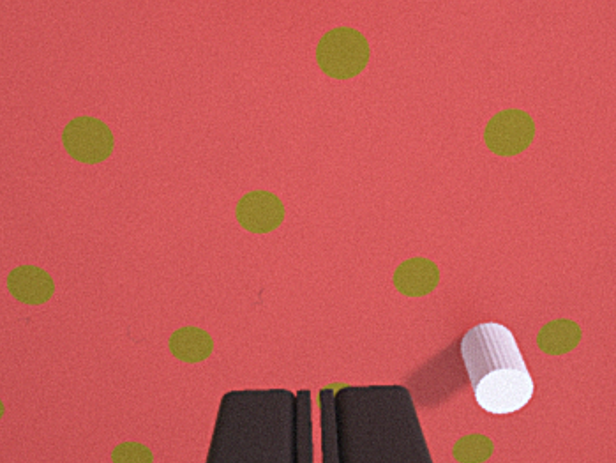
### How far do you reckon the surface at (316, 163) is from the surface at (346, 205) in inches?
0.7 in

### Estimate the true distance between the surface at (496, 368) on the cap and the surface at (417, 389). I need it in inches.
1.7 in

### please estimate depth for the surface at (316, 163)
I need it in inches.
10 in

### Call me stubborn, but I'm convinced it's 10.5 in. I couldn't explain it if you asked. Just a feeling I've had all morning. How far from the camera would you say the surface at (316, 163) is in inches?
10 in

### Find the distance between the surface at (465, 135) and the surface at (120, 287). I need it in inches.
4.9 in

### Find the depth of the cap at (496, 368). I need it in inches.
10.4 in

